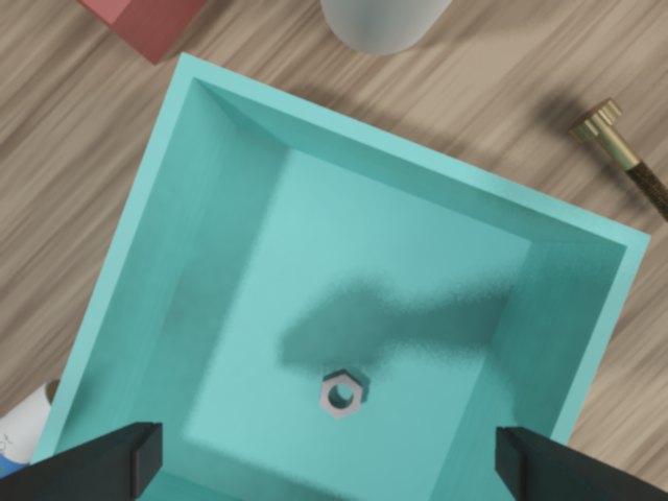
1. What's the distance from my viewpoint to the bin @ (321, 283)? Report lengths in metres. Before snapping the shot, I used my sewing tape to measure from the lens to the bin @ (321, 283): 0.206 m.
0.206 m
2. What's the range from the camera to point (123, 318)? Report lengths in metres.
0.156 m
